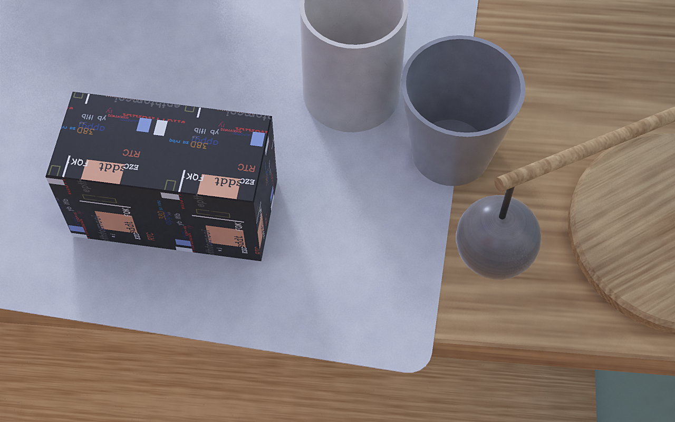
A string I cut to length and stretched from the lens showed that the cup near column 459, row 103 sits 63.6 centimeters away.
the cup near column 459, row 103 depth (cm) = 63.6
